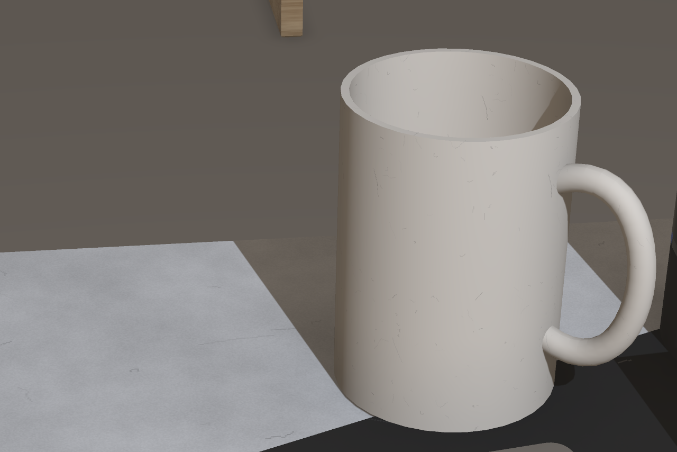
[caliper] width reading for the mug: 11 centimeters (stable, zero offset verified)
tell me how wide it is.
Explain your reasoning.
Real size = 11.0 cm (given)
Answer: 11.0 cm
